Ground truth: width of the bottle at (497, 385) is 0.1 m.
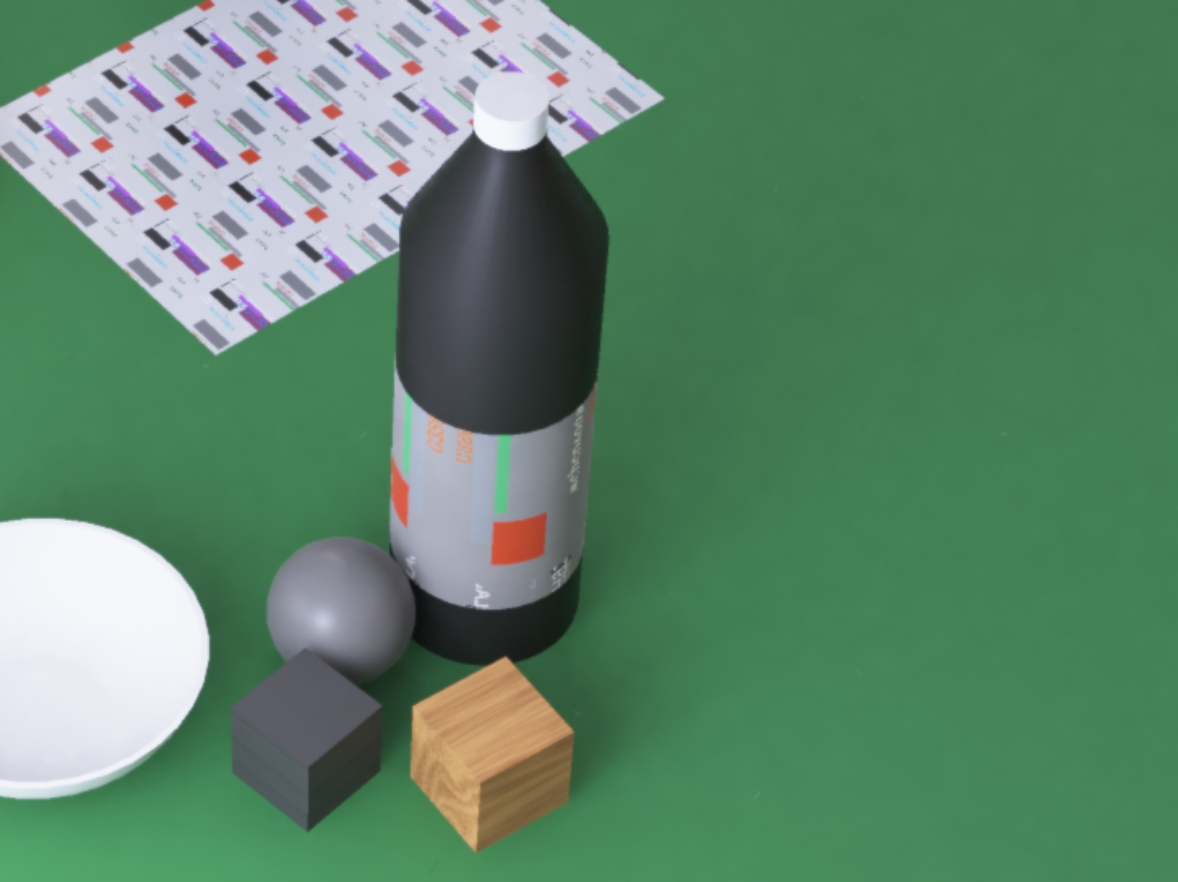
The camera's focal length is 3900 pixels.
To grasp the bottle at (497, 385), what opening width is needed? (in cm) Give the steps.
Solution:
Physical size = 10.0 cm (your figure)
No estimate is needed, so the answer is 10.0 cm.
